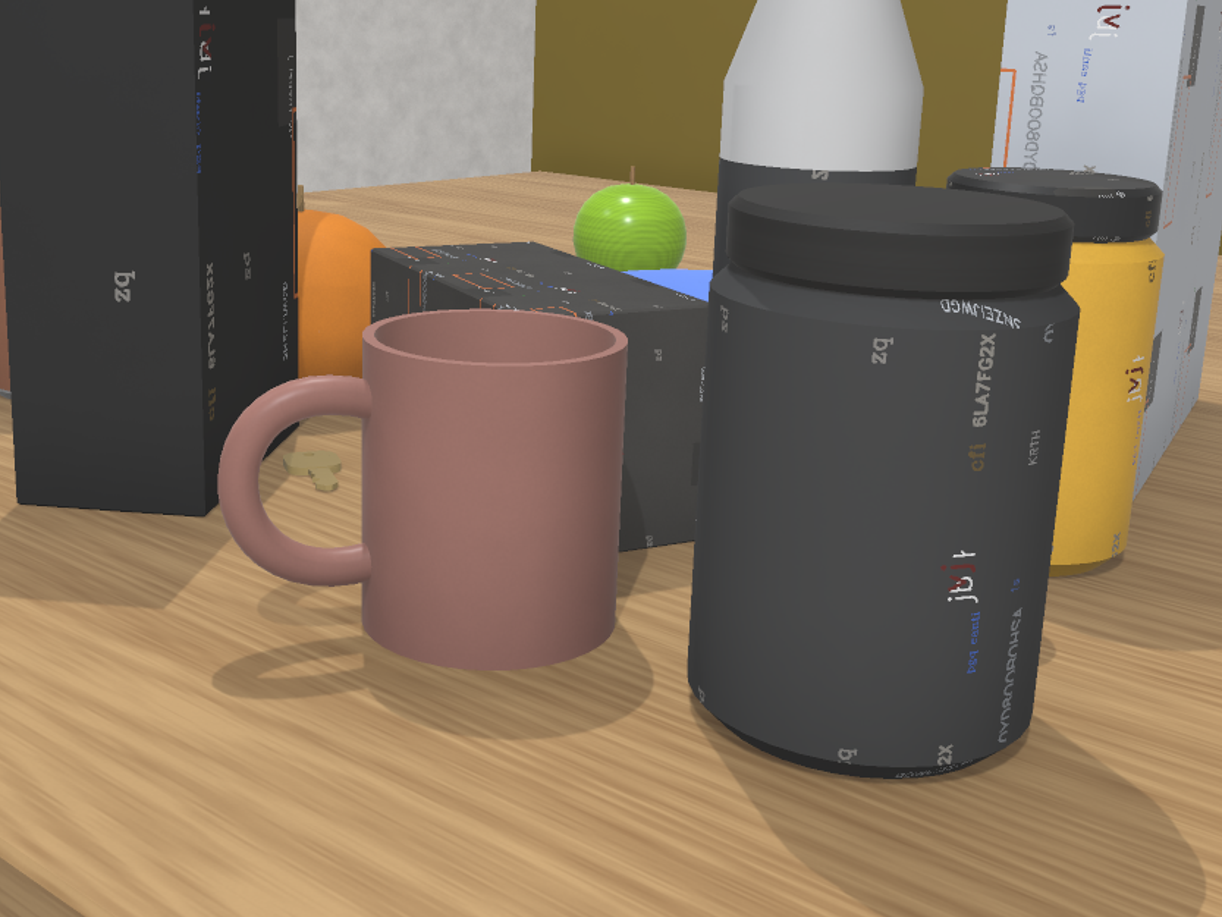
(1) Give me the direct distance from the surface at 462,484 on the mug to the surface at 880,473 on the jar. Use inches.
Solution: The vector from the surface at 462,484 on the mug to the surface at 880,473 on the jar has a length of 4.1 in.
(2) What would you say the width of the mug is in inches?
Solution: The span of the mug from edge to edge is 3.9 in.
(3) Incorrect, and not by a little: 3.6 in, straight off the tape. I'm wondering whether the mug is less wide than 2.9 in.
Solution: No.
